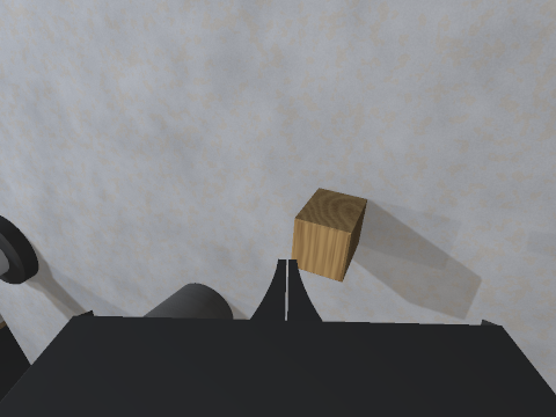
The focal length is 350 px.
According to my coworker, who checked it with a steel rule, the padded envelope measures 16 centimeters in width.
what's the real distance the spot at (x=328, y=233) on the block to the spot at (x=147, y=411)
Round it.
14 centimeters
